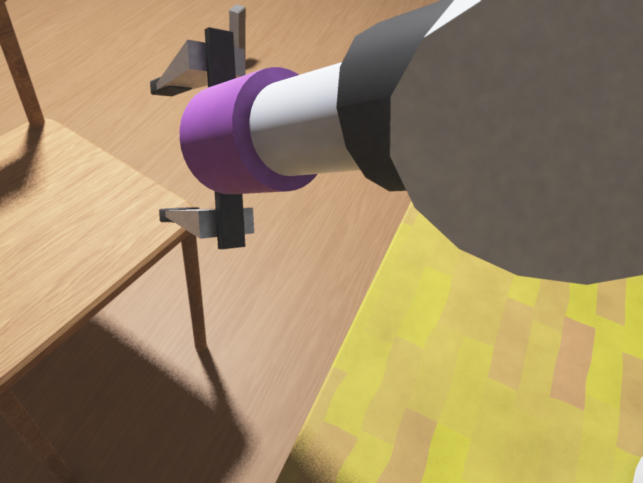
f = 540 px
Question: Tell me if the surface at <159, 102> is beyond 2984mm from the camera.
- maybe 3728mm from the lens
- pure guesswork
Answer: no

